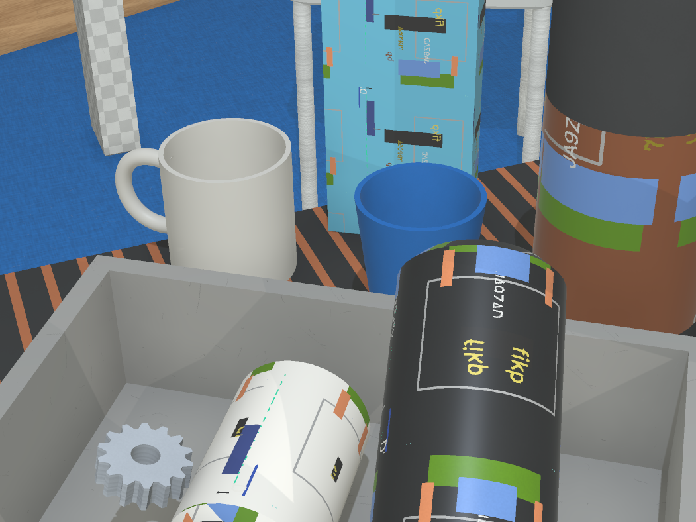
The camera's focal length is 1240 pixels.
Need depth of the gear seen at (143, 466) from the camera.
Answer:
51 centimeters
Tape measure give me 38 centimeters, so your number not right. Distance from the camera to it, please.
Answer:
38 centimeters
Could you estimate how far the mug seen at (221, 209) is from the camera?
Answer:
51 centimeters
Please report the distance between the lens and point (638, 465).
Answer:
44 centimeters
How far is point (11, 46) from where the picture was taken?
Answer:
215 centimeters
